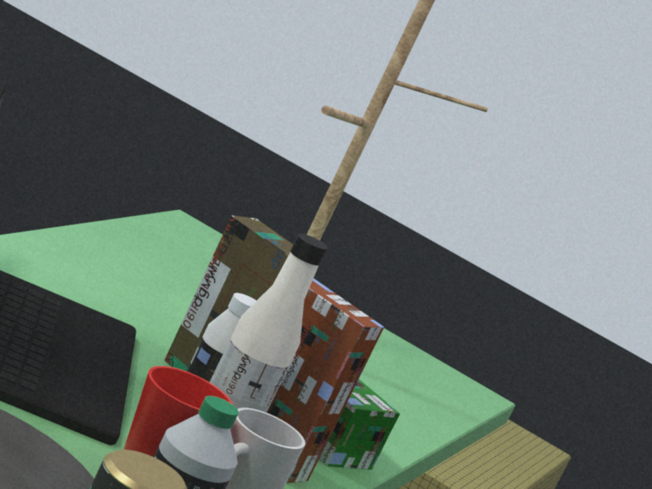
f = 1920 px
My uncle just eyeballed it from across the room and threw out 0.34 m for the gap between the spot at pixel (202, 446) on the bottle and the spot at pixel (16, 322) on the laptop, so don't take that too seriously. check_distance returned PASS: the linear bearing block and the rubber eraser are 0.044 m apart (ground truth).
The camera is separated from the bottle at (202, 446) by 1.54 m.
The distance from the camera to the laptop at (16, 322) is 1.88 m.
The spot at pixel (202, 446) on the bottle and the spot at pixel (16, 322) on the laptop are 0.4 m apart.
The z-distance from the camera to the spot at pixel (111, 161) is 5.46 m.
